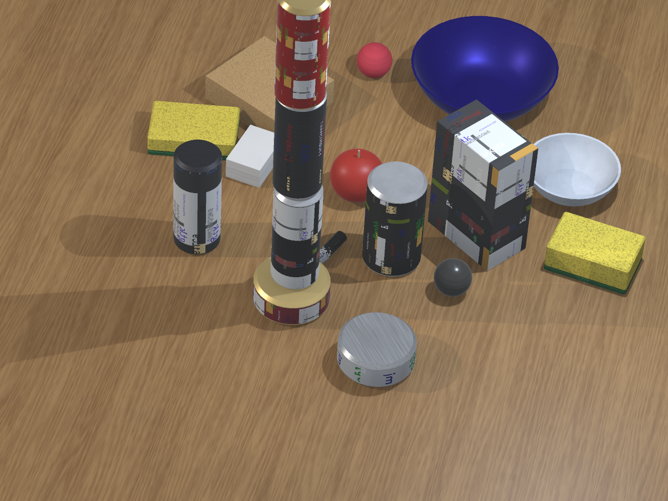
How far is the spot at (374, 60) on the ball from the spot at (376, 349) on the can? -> 47 centimetres.
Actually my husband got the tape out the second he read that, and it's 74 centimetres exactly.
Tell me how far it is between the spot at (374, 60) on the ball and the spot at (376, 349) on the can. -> 74 centimetres.
